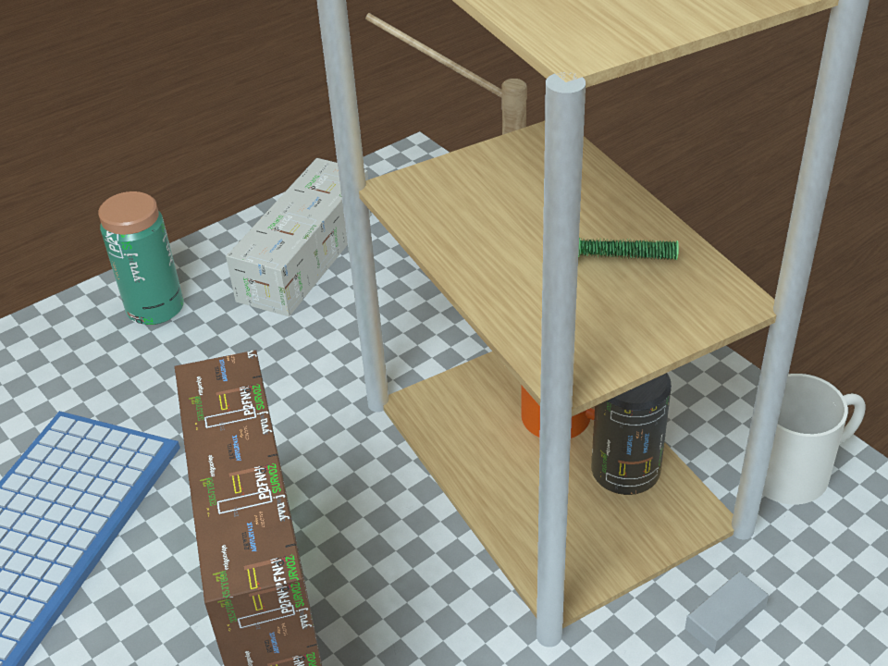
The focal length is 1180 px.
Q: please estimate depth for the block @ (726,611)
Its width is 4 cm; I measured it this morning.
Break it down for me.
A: Real span: about 4.0 cm (your figure)
Opposite edges: (711, 594), (742, 628)
Span in pixels = sqrt((742 - 711)^2 + (628 - 594)^2) = 46 px
Distance = focal length * real span / span in pixels = 1180 * 4.0 / 46 = 102.6 cm
